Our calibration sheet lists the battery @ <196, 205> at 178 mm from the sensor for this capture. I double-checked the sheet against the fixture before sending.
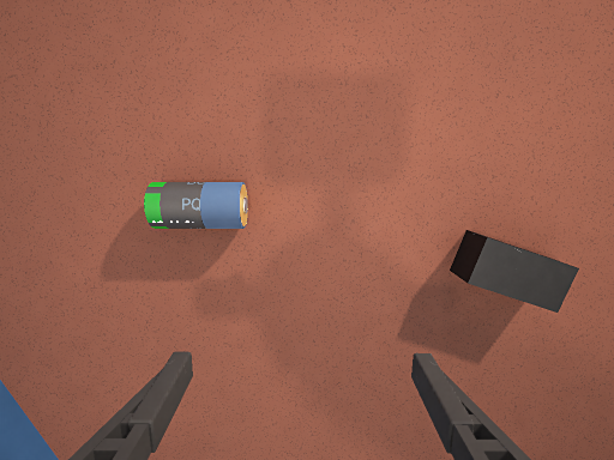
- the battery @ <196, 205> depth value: 178 mm
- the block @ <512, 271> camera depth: 184 mm
